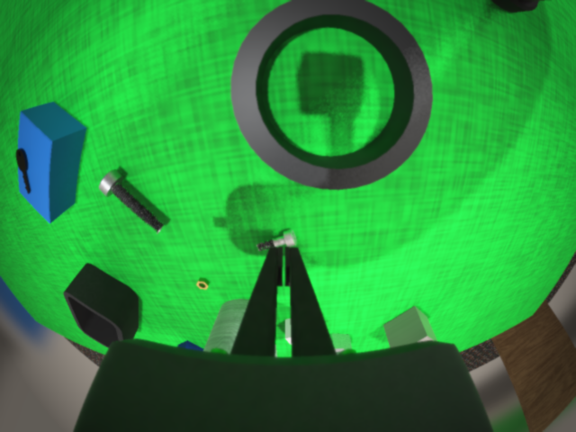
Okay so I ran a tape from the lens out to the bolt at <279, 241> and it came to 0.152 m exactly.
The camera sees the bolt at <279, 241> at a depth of 0.152 m.
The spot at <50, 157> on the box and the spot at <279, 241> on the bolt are 0.174 m apart.
